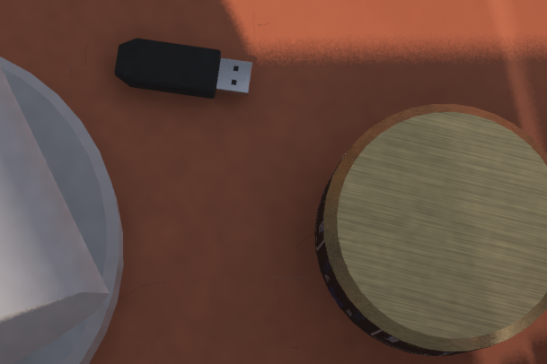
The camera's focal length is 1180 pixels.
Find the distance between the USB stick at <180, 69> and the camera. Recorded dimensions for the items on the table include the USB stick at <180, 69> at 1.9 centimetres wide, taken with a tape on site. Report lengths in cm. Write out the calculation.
True span = 1.9 cm (as stated)
Edges: (179, 93), (186, 45)
Span in the image = √((186 − 179)² + (93 − 45)²) = 49 px
Distance from the camera = focal length × true span / span in the image = 1180 × 1.9 / 49 = 45.8 cm
